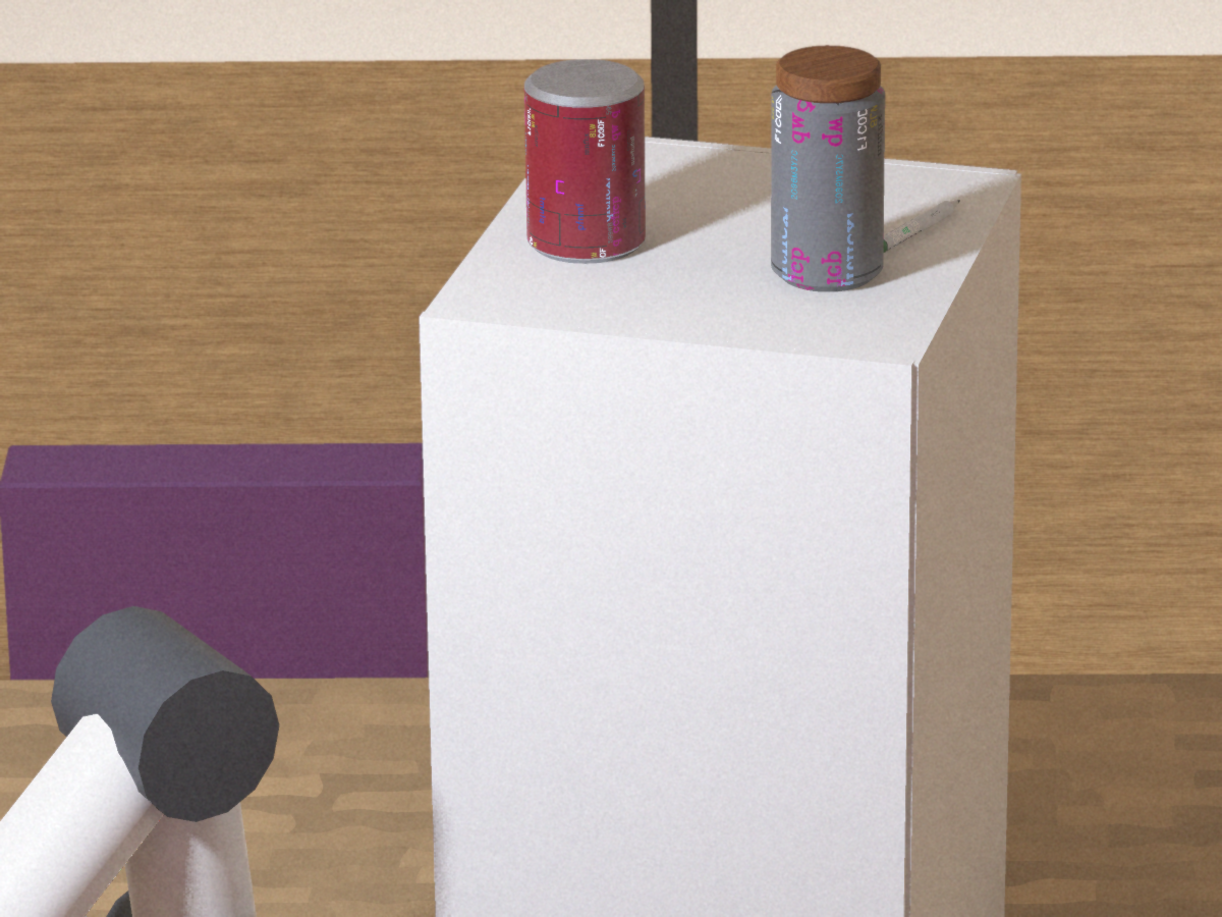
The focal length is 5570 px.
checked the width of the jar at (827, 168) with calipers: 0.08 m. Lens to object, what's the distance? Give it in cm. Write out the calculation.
Physical size ≈ 8.0 cm (from the question)
Endpoints: (771, 168), (884, 168)
Size in pixels = 884 − 771 = 113 px
Depth = focal length × physical size ÷ size in pixels = 5570 × 8.0 ÷ 113 = 394.3 cm
